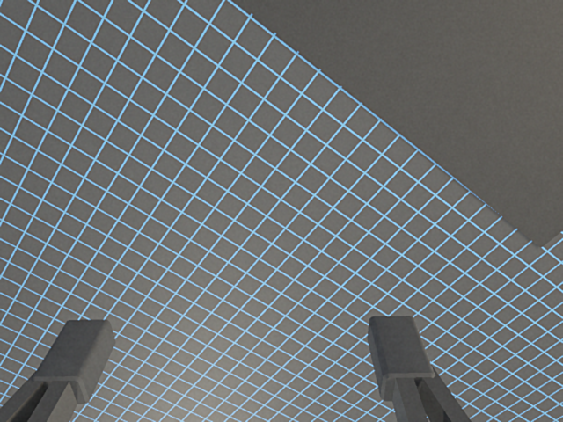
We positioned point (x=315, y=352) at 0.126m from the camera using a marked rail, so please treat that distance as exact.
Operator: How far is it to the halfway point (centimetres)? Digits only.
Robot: 6.3
